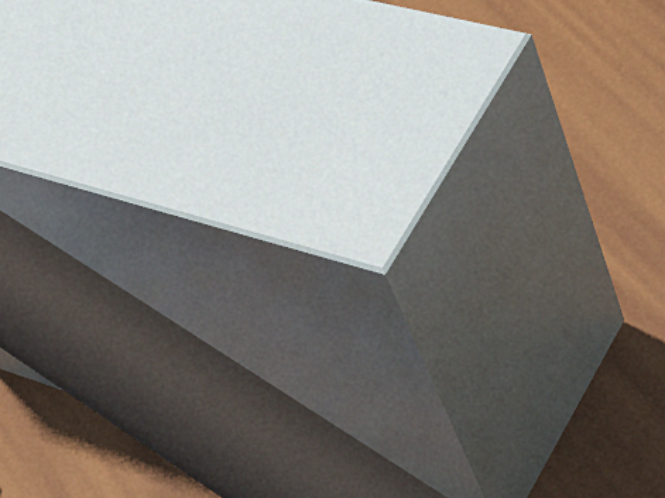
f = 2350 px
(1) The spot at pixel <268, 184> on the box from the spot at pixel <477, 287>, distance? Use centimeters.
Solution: 4.7cm
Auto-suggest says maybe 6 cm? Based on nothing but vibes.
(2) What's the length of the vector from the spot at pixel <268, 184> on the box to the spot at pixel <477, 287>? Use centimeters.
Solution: 4.7cm
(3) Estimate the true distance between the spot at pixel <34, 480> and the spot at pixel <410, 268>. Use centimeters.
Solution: 14.9cm
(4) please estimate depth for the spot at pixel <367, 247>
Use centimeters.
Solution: 43.8cm
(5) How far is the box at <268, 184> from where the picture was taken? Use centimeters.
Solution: 45.5cm
